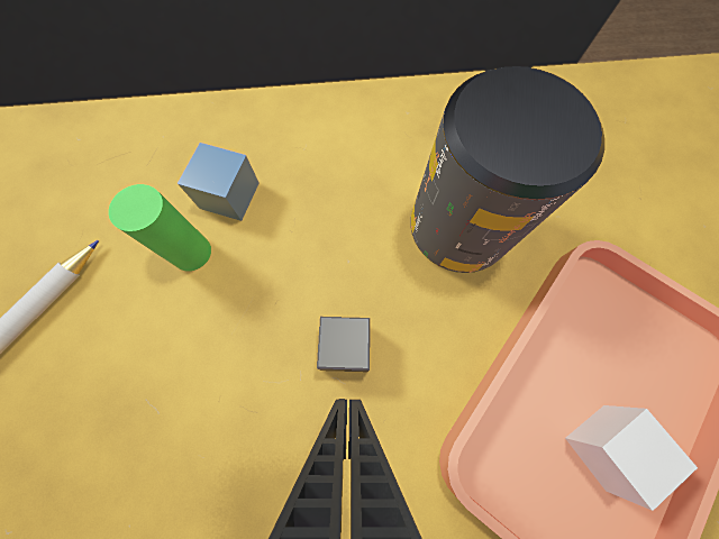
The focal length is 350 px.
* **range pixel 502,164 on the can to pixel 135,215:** 7.3 in
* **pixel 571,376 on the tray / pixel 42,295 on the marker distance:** 13.8 in
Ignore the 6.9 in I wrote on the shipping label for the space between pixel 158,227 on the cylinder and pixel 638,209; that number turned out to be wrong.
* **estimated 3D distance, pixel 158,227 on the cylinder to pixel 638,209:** 13.2 in
